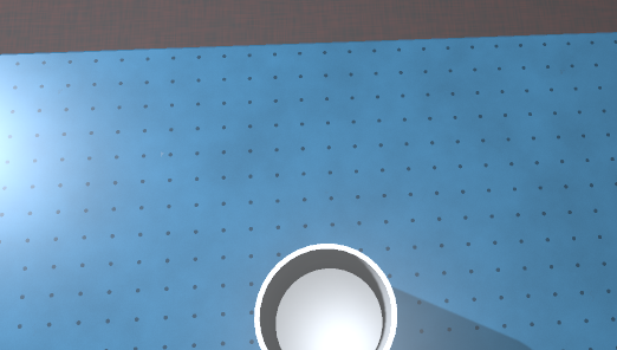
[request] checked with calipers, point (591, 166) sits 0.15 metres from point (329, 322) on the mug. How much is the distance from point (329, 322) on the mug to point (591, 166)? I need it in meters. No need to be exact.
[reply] According to the information above, 0.15 metres.
